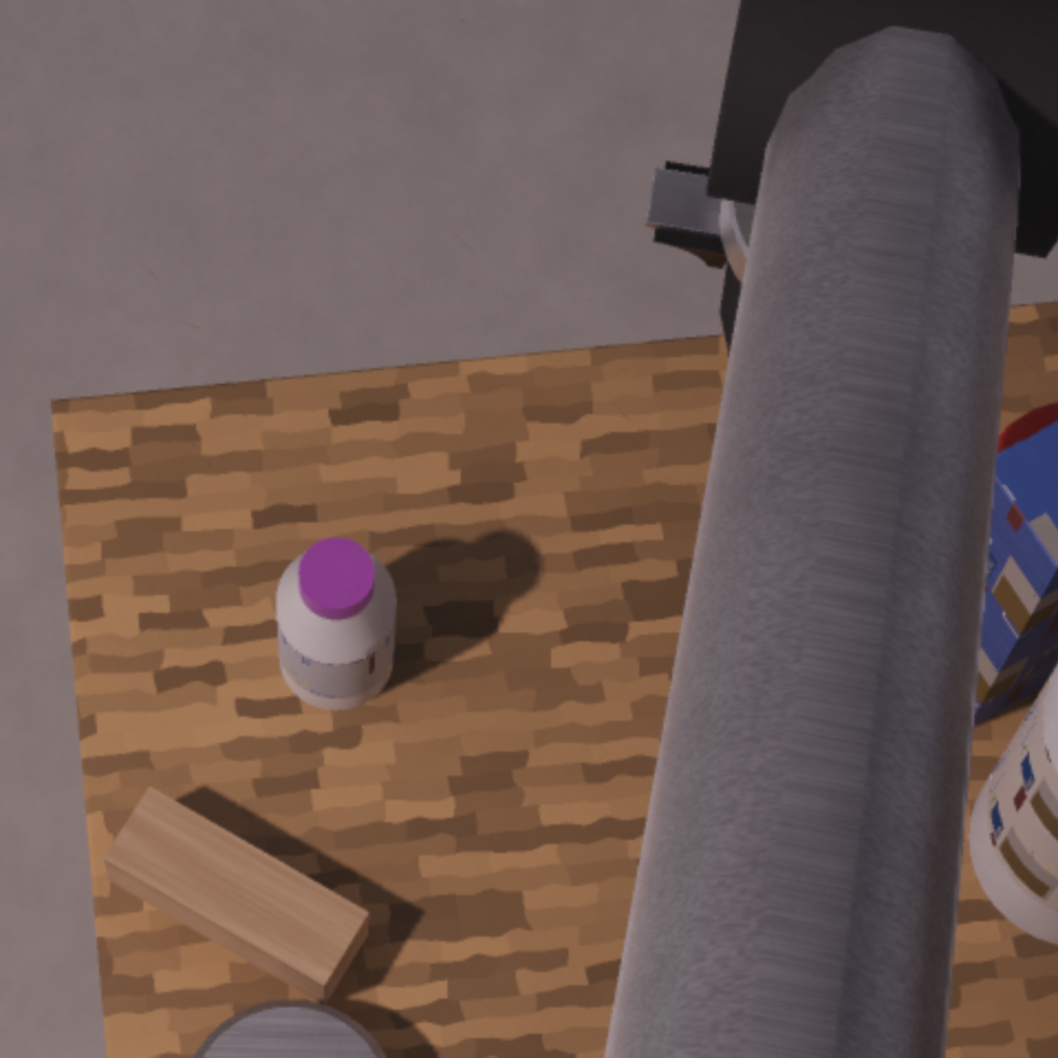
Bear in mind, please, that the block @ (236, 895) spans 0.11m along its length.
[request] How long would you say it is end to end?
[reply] 0.11m
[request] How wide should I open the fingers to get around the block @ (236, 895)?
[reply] 0.04m
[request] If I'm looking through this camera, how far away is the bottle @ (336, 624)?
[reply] 1.37m
